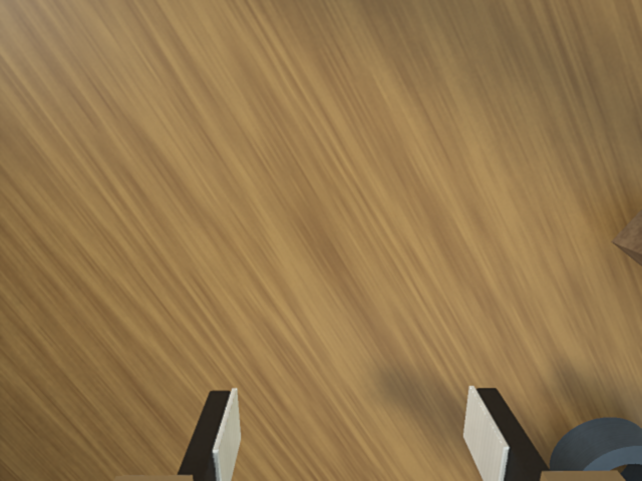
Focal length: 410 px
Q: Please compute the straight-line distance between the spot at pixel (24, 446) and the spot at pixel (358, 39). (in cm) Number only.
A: 25.1
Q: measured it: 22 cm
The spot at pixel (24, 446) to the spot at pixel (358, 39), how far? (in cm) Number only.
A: 22
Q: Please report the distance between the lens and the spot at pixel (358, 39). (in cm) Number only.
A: 13.7
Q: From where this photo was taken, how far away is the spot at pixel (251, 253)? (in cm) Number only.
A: 15.8
